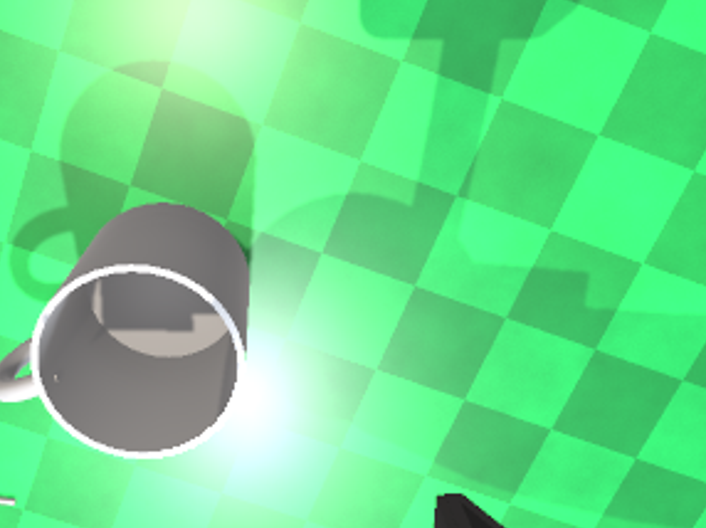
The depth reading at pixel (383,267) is 38.1 cm.
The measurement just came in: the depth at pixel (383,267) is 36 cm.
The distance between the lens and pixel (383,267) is 36 cm.
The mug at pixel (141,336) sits 35.5 cm from the camera.
